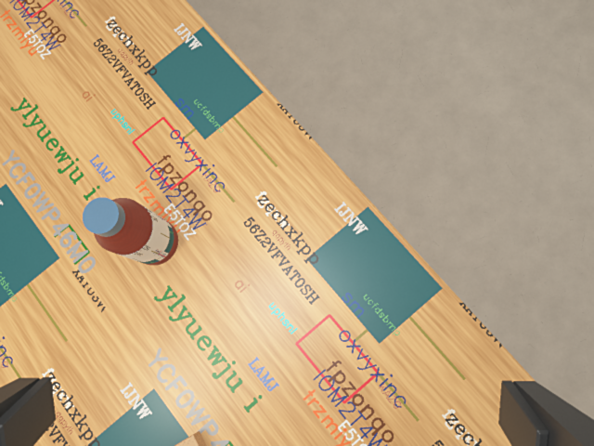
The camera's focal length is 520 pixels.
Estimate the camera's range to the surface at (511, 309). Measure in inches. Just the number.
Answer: 49.3
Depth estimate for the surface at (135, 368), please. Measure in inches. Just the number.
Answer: 20.1
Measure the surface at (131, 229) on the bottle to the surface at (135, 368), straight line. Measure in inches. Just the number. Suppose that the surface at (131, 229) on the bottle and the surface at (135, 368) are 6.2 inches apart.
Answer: 6.2
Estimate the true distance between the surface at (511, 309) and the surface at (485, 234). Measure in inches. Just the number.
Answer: 7.5
